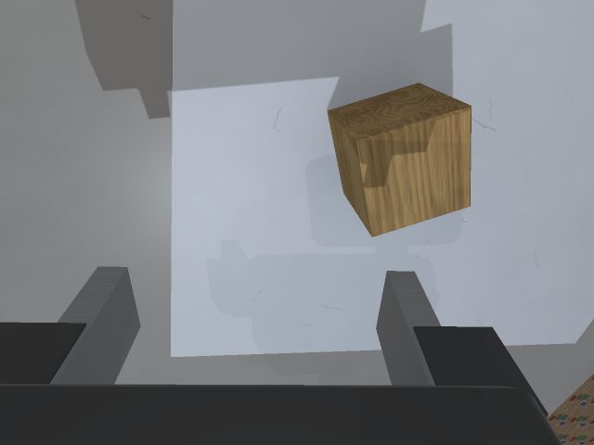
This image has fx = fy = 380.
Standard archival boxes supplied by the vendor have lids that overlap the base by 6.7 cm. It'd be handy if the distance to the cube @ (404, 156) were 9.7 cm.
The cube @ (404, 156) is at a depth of 13.5 cm.
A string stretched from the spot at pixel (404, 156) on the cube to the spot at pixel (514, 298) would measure 17.5 cm.
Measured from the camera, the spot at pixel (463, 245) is 21.9 cm away.
